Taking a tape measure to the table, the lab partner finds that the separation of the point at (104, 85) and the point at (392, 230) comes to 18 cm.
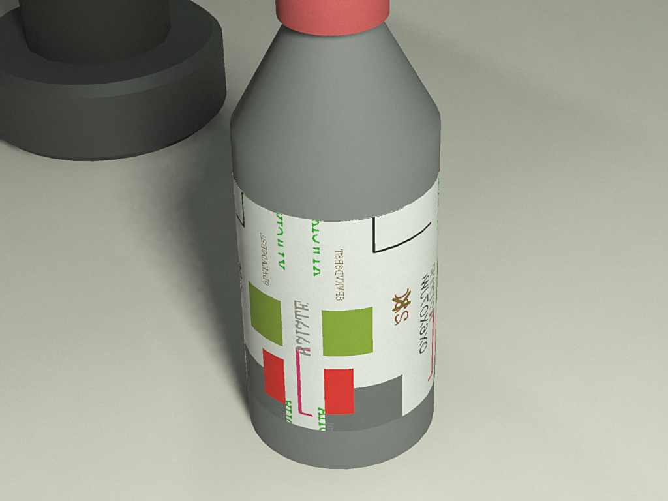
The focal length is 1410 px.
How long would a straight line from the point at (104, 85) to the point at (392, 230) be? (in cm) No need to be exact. 18 cm
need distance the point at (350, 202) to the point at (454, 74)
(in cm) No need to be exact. approx. 23 cm
